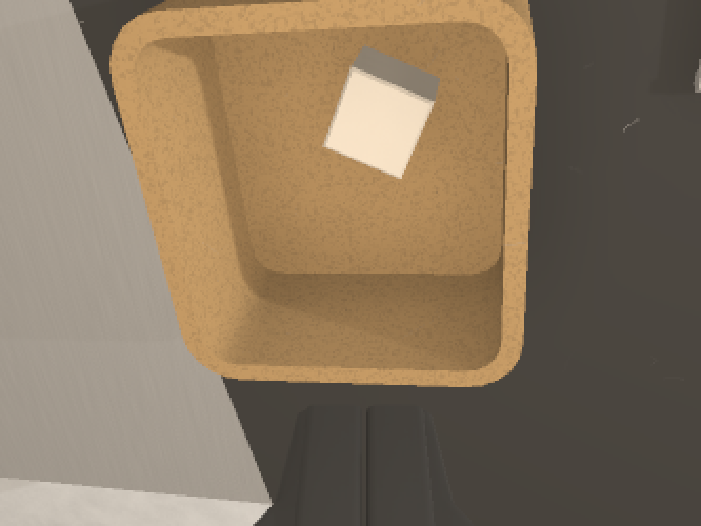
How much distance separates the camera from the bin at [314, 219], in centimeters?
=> 30 cm
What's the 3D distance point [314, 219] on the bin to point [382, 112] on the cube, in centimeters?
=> 7 cm
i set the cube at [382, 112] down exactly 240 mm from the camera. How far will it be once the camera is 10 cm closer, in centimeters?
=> 14 cm
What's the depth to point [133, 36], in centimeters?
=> 20.4 cm
